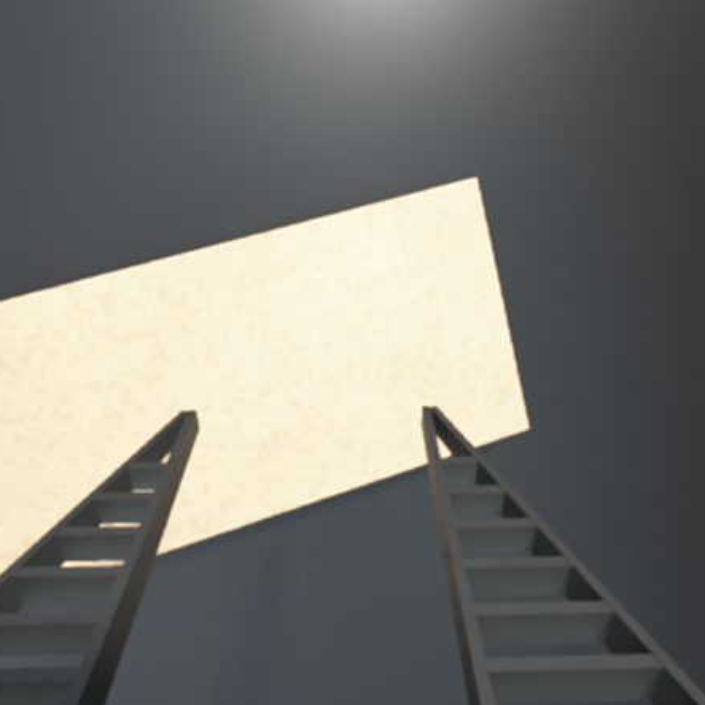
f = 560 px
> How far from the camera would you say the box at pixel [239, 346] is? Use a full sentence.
Along the camera's viewing axis, the box at pixel [239, 346] is 198 mm out.
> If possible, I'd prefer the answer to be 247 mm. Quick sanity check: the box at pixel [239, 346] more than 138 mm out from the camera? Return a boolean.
true
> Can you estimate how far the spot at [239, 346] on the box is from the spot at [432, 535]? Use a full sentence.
Measured point to point, the spot at [239, 346] on the box and the spot at [432, 535] are 127 mm apart.
